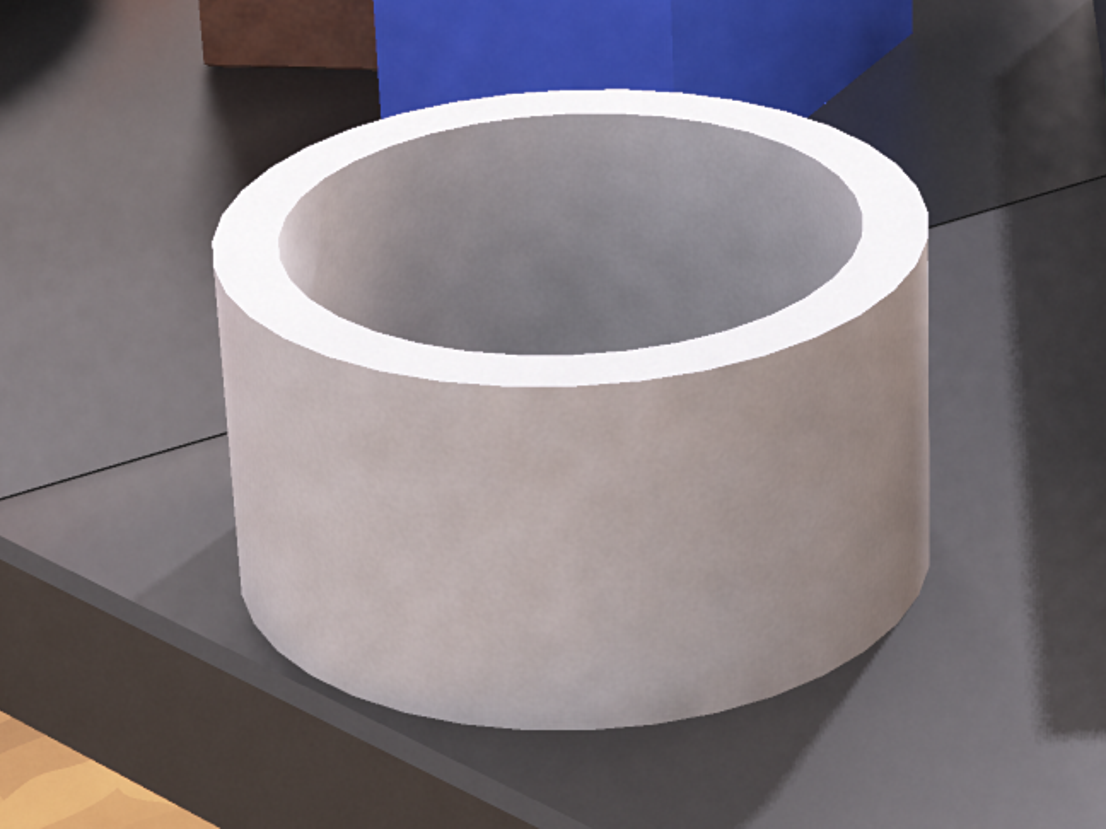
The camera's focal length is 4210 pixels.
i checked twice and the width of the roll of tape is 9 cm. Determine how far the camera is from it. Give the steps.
Physical size ≈ 9.0 cm (given)
Edge pixels: (225, 412), (926, 407)
Apparent size = √((926 - 225)² + (412 - 407)²) = 701 px
Distance = focal length × physical size / apparent size = 4210 × 9.0 / 701 = 54.1 cm
